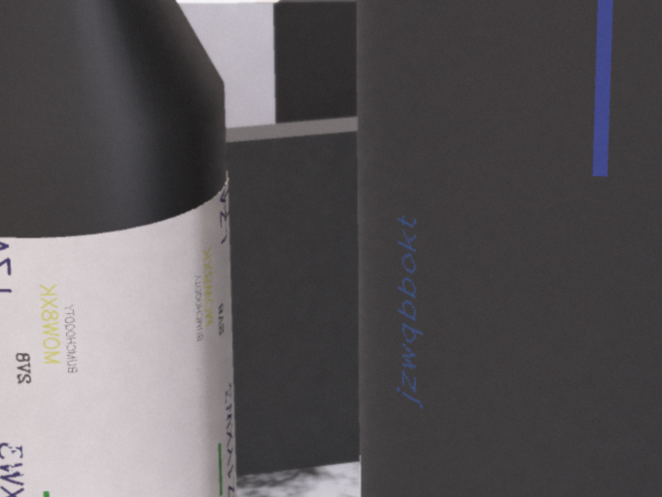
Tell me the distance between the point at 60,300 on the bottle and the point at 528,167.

Measured point to point, the point at 60,300 on the bottle and the point at 528,167 are 8.1 cm apart.

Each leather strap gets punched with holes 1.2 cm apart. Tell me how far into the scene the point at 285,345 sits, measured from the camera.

The depth at the point at 285,345 is 49.2 cm.

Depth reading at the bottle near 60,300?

In camera coordinates, the bottle near 60,300 has a depth of 36.9 cm.

